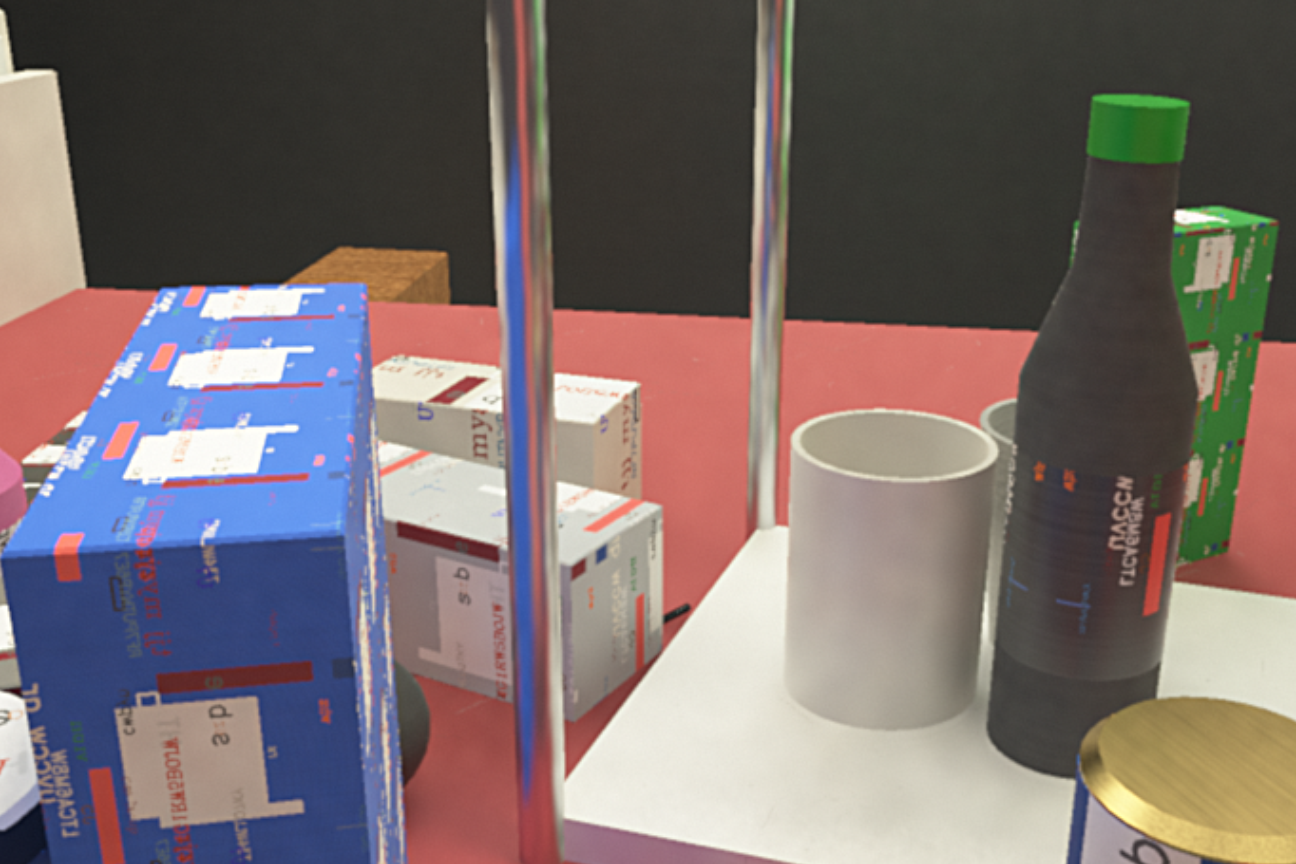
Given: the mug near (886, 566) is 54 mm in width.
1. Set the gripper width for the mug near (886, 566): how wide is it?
54 mm.
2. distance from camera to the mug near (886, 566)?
379 mm.
